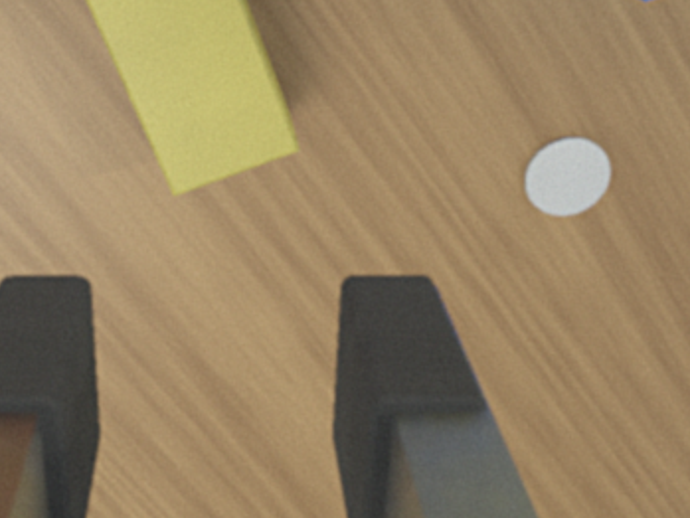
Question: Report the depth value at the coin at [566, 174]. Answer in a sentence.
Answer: It's 26.4 cm away.

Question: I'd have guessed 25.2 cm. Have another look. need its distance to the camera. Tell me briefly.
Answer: Maybe 26.4 cm.

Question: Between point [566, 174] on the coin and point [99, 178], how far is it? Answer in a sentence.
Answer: My estimate is 12.6 cm.

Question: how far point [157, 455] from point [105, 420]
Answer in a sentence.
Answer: I'd say 2 cm.

